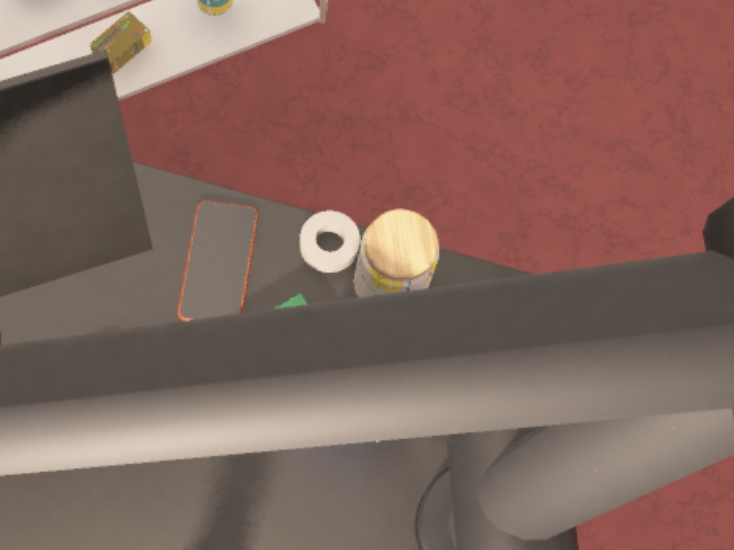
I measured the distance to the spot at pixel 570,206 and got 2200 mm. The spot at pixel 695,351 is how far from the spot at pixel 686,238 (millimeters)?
about 1682 mm
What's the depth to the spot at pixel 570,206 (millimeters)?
2200 mm
